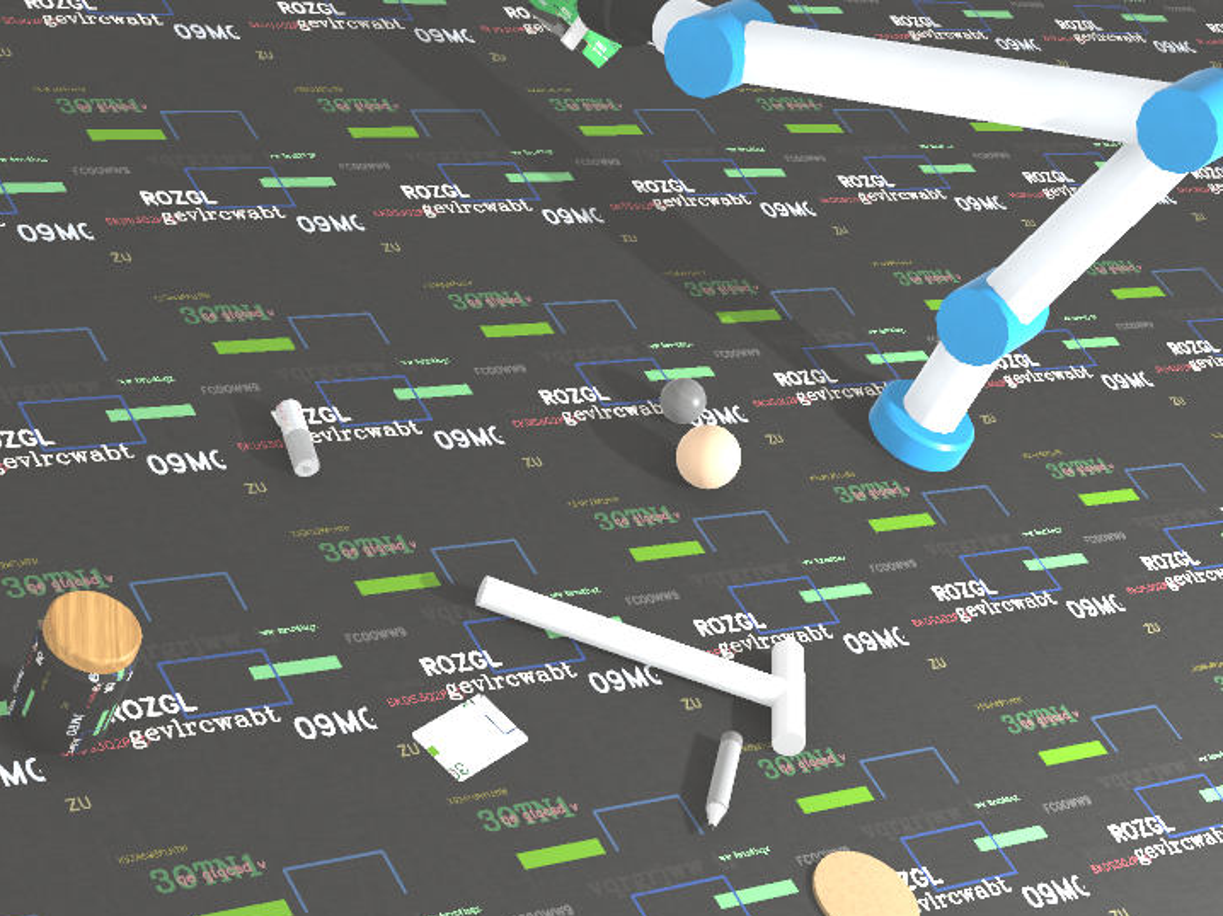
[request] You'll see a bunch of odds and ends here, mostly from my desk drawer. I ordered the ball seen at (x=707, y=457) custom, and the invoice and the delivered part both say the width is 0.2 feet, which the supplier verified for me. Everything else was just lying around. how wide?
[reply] 0.2 feet
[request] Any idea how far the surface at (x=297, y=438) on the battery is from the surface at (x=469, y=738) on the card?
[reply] Around 1.1 feet
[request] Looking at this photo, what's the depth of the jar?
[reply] Around 7.2 feet
